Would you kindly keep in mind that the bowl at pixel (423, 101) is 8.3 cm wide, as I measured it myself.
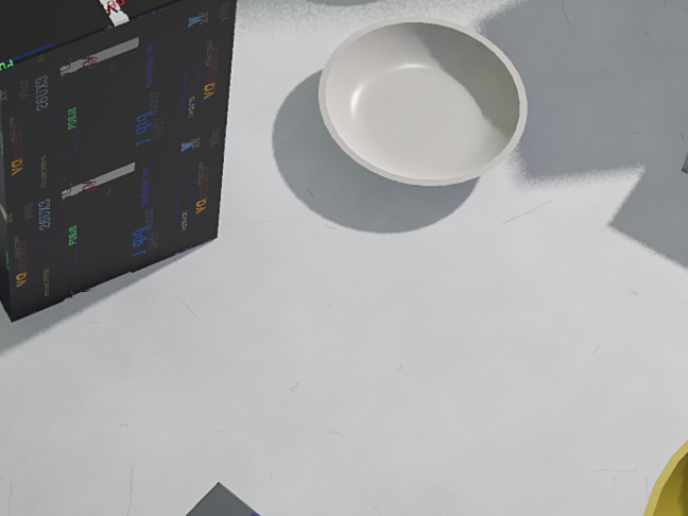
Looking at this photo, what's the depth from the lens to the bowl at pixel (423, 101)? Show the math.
Real size ≈ 8.3 cm (given)
Opposite edges: (319, 101), (526, 101)
Size in the image = 526 − 319 = 207 px
Focal length ≈ 2420 px
Depth = focal length × real size / size in the image = 2420 × 8.3 / 207 = 97.0 cm
